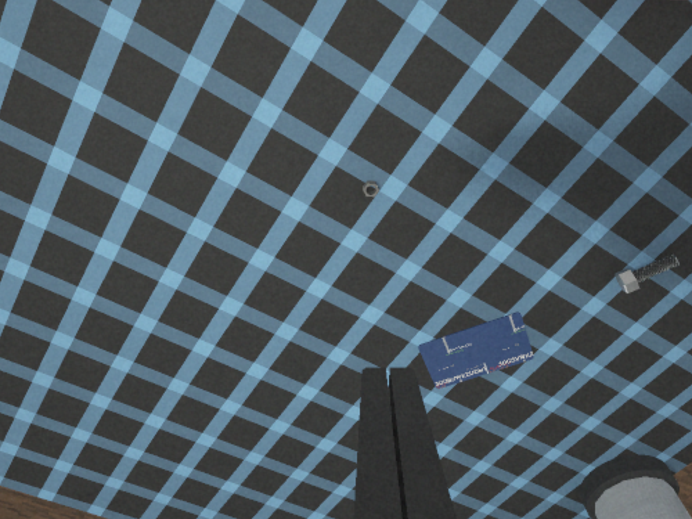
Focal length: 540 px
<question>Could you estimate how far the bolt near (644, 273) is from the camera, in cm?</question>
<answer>40.6 centimetres.</answer>
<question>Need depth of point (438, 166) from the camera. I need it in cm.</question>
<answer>36.5 centimetres.</answer>
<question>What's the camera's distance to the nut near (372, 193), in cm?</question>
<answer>37 centimetres.</answer>
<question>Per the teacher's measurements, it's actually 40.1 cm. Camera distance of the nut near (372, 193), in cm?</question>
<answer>40.1 centimetres.</answer>
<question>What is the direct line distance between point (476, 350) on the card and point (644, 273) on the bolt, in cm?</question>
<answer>15 centimetres.</answer>
